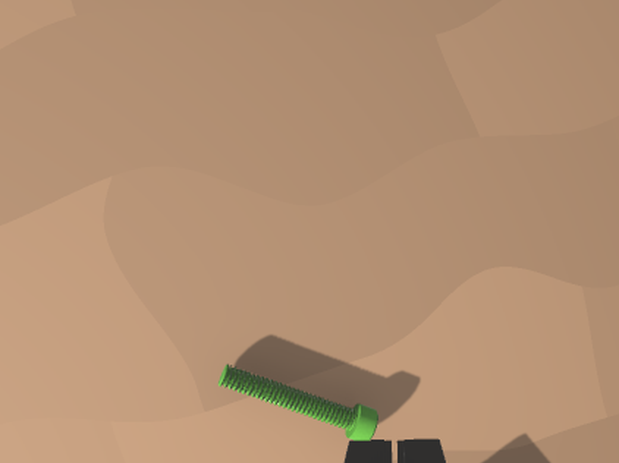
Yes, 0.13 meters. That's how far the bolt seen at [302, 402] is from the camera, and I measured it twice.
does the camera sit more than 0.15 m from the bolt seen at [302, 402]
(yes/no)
No
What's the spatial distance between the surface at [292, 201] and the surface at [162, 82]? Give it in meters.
0.038 m
